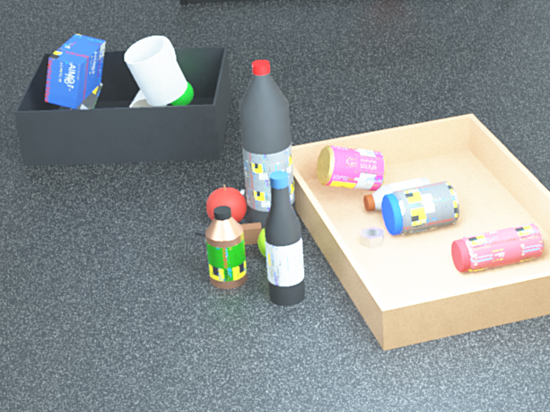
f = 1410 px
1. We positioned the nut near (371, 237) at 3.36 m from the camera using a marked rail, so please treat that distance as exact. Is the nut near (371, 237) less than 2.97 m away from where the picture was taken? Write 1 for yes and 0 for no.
0
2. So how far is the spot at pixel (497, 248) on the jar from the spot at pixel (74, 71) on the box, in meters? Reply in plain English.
The Euclidean distance from the spot at pixel (497, 248) on the jar to the spot at pixel (74, 71) on the box measures 1.31 m.
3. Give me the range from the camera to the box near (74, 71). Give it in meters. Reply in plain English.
Relative to the camera, the box near (74, 71) sits at a depth of 3.84 m.
